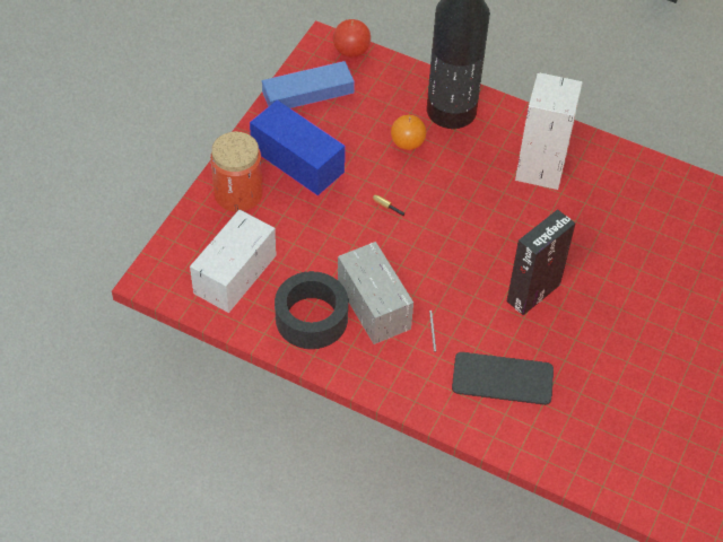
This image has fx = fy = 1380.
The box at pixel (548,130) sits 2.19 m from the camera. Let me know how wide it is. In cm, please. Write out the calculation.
Depth = 219.0 cm (as stated)
Edges: (525, 125), (569, 135)
Size in the image = sqrt((569 - 525)**2 + (135 - 125)**2) = 45 px
Physical size = depth * size in the image / focal length = 219.0 * 45 / 1380 = 7.1 cm
